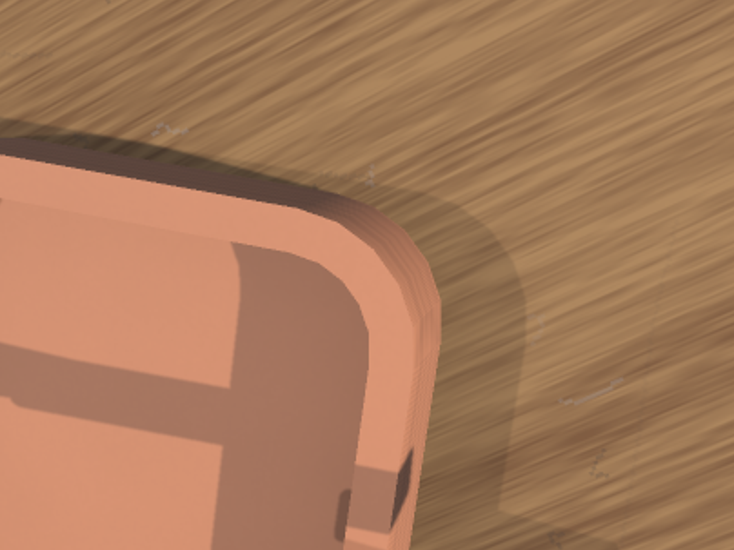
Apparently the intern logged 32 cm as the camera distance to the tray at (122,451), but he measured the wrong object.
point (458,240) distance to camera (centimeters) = 16
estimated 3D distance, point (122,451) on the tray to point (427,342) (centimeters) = 5
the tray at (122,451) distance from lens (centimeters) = 17
